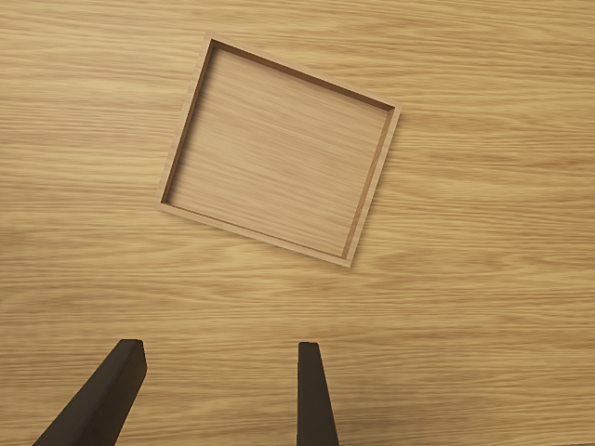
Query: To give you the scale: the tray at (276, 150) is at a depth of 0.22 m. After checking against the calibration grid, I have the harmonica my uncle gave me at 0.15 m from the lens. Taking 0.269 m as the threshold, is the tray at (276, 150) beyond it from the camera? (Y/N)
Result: N
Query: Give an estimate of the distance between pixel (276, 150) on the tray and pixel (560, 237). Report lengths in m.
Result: I get 0.183 m.
